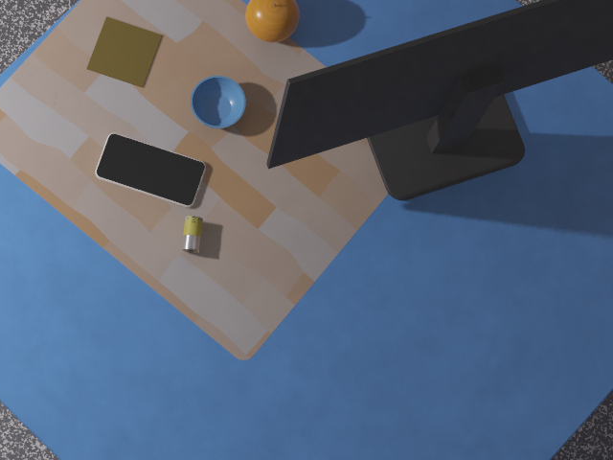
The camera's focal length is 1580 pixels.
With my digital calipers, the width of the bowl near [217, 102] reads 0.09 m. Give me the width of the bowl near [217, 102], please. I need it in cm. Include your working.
Actual span ≈ 9.0 cm (given)
There's nothing to calculate: the width is 9.0 cm.
